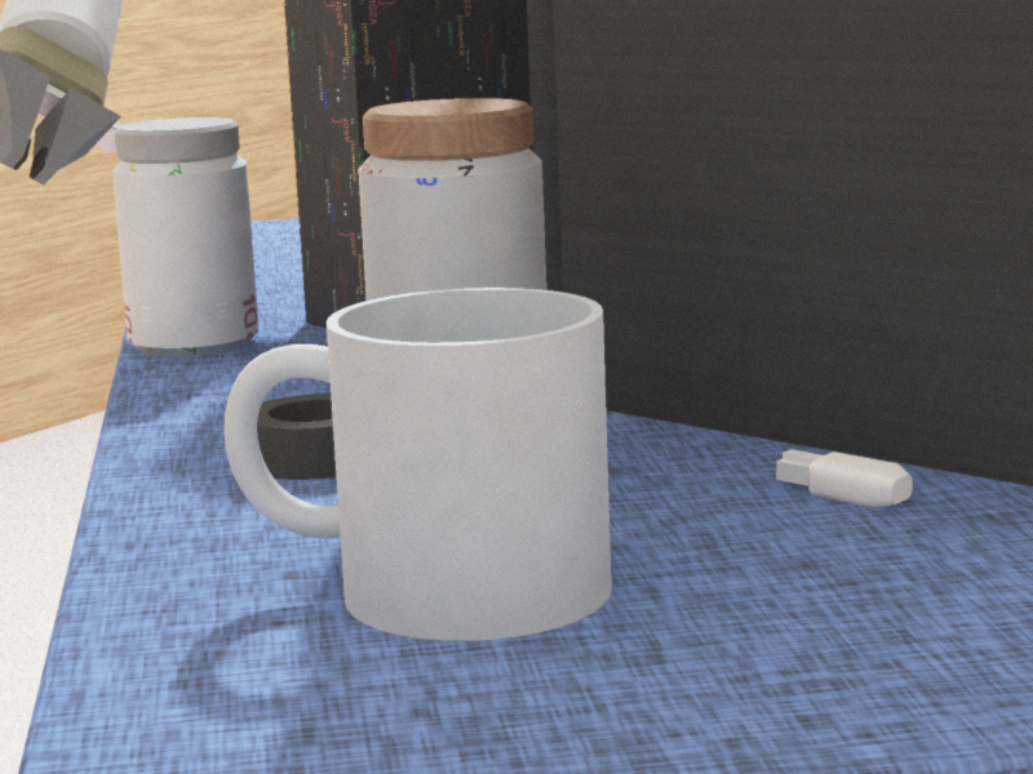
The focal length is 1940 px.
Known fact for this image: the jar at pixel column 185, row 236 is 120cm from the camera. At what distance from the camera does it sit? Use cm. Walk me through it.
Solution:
Depth ≈ 120.0 cm (from the question)
There's nothing to calculate: the depth is 120.0 cm.
